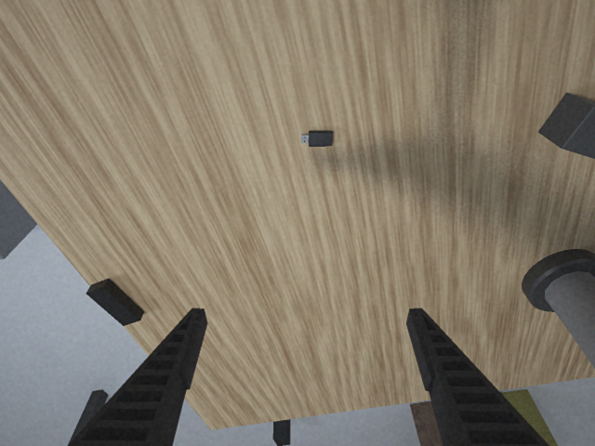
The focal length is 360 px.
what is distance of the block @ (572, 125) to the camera Somewhere near 11.9 in.
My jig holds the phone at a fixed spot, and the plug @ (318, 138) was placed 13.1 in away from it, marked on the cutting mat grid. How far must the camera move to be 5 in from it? That comes to 8.1 in.
